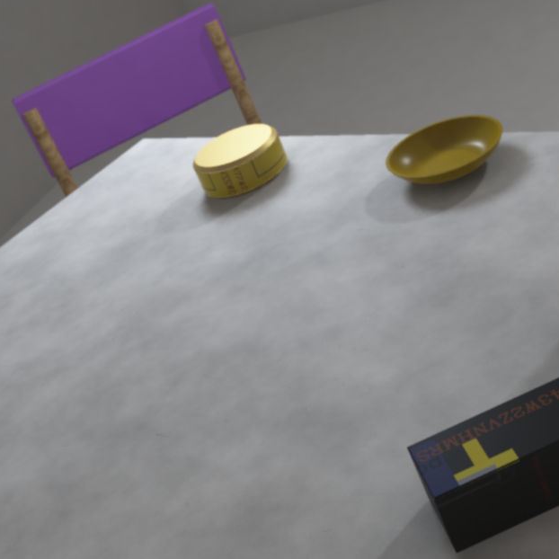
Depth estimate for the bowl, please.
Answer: 35 inches
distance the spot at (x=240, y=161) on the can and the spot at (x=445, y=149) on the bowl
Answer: 7 inches
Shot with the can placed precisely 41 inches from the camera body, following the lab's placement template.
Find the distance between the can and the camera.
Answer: 41 inches
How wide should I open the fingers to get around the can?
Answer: 3 inches
